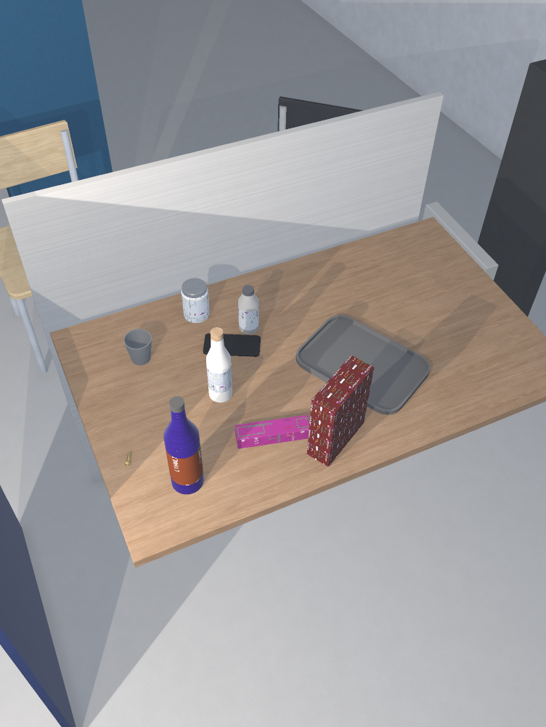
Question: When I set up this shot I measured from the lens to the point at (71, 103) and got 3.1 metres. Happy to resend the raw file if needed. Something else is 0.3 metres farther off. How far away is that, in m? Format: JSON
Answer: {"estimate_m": 3.4}

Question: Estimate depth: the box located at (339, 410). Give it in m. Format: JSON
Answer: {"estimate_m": 1.6}

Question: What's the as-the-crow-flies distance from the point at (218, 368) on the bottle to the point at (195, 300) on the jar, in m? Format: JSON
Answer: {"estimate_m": 0.3}

